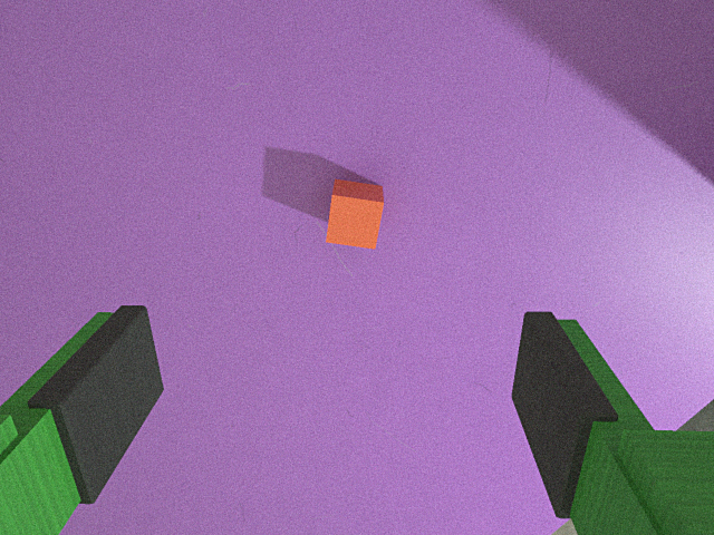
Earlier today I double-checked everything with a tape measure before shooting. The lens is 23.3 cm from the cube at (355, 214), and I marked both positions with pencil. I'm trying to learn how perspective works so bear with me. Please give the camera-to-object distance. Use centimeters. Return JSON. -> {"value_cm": 23.3}
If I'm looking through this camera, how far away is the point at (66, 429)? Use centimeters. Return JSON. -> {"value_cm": 8.8}
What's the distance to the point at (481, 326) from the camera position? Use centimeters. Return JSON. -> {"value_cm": 29.1}
